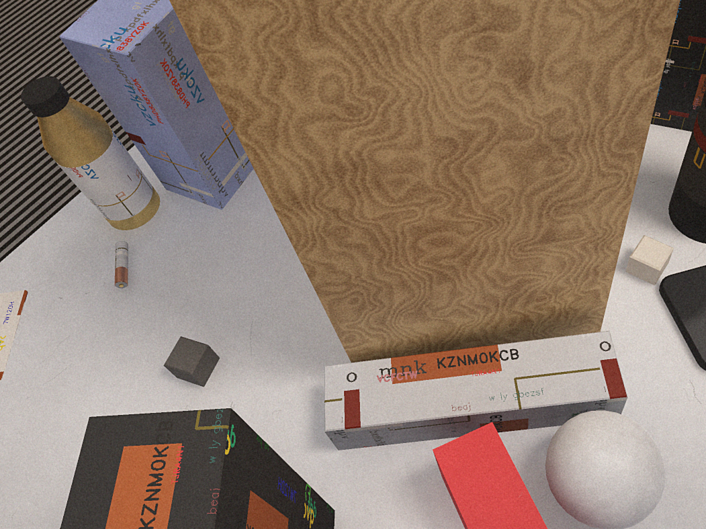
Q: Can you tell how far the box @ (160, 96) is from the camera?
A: 48.7 cm from the camera.
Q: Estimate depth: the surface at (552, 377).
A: It's roughly 40.1 cm from the lens.
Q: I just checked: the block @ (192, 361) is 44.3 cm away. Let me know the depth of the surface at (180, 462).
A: 24.2 cm.
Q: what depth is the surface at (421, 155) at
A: That's 26.2 cm.
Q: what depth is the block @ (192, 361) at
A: 44.3 cm.
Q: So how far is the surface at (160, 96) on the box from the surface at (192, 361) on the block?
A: Straight line: 18 cm.
